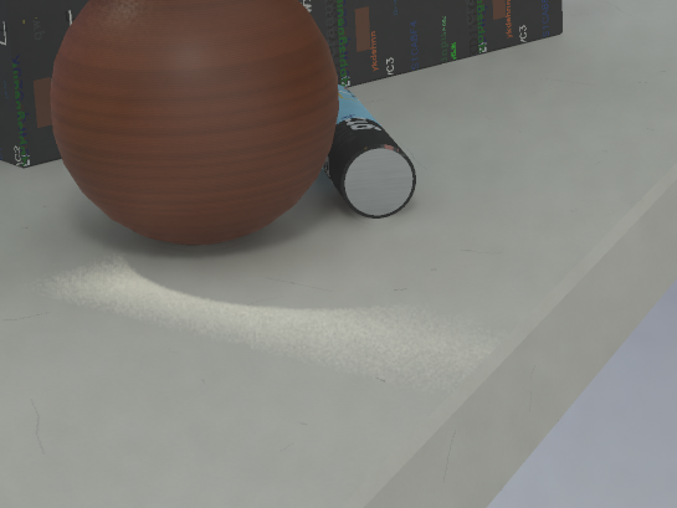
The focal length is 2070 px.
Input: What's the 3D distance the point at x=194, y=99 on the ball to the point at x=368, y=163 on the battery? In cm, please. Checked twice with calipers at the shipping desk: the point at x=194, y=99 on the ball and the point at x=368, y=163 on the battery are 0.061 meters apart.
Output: 6.1
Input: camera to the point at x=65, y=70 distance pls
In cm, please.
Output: 45.9
